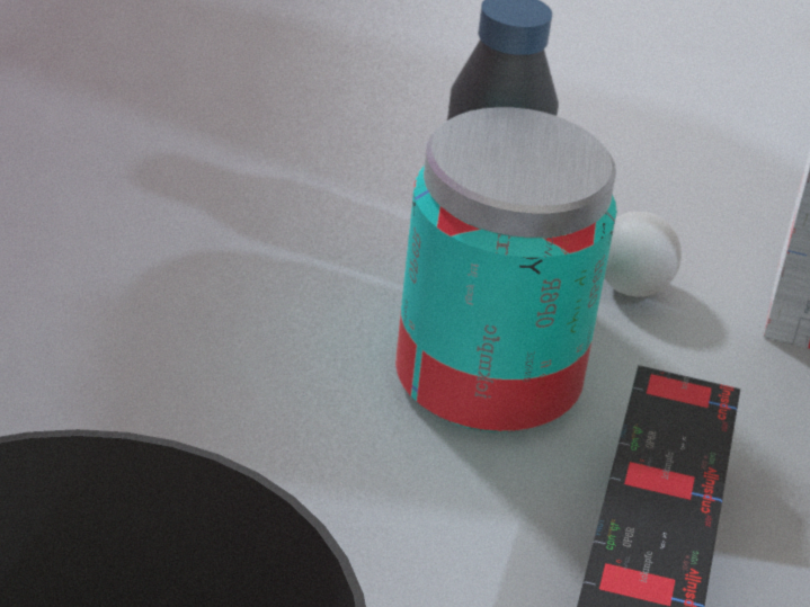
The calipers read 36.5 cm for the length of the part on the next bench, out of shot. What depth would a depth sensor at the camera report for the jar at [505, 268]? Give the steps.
True size ≈ 13.1 cm
Edges: (472, 429), (531, 111)
Size in pixels = sqrt((531 - 472)^2 + (429 - 111)^2) = 323 px
Focal length ≈ 1640 px
Depth = focal length * true size / size in pixels = 1640 * 13.1 / 323 = 66.5 cm
